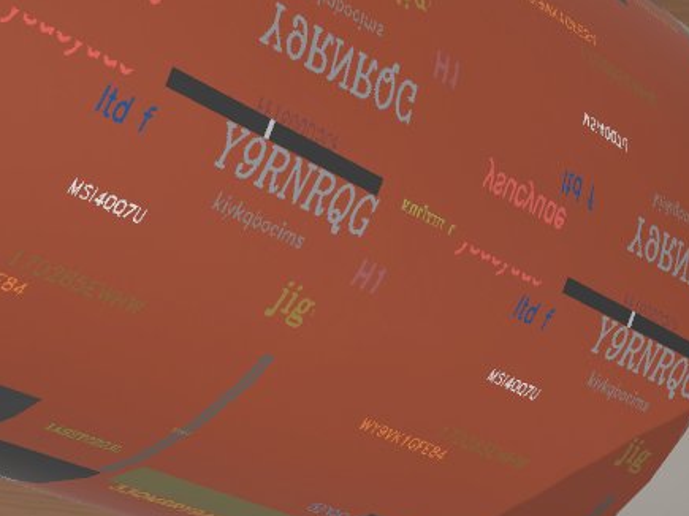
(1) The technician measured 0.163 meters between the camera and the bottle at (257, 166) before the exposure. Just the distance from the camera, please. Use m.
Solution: 0.163 meters
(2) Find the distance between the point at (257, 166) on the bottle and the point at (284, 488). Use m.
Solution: Approx. 0.039 meters
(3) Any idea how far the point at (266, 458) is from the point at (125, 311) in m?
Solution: Approx. 0.027 meters
